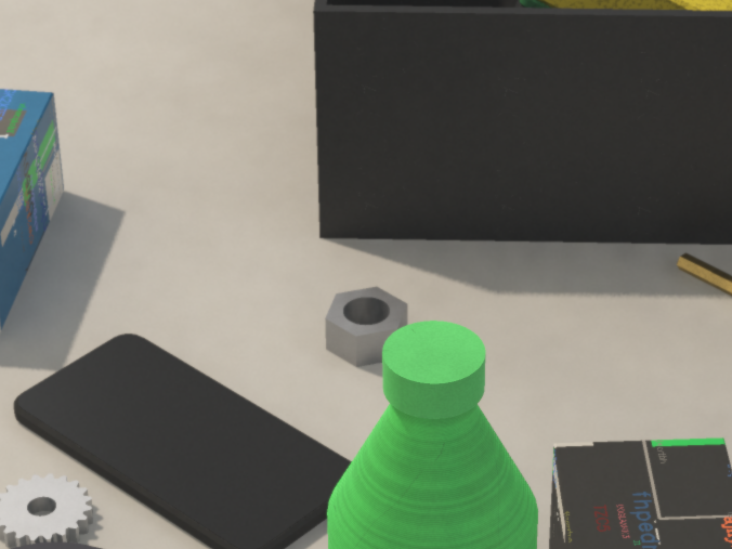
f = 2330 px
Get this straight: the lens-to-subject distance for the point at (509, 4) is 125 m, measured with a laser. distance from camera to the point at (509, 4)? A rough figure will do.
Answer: It looks closer to 125 centimeters, so I'd double-check that 125 m.
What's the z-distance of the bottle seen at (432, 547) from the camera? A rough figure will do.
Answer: 68 centimeters.
